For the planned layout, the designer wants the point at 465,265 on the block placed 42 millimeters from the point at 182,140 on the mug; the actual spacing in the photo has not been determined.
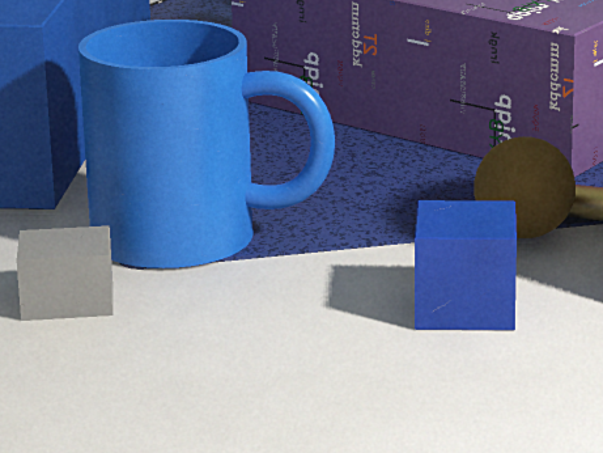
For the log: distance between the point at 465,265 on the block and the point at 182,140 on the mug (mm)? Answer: 129
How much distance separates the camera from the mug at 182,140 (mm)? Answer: 843
